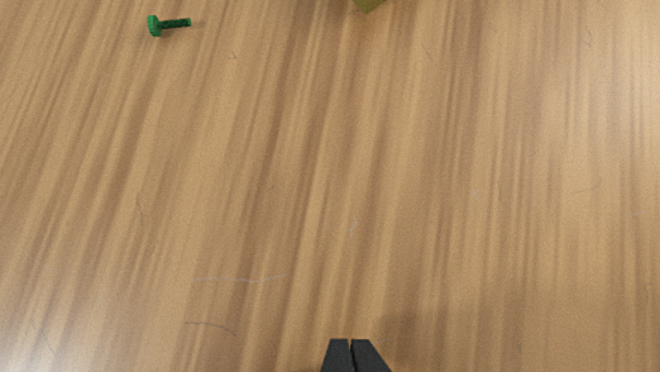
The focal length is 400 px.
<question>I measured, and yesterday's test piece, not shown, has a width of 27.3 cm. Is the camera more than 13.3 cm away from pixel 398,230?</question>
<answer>yes</answer>
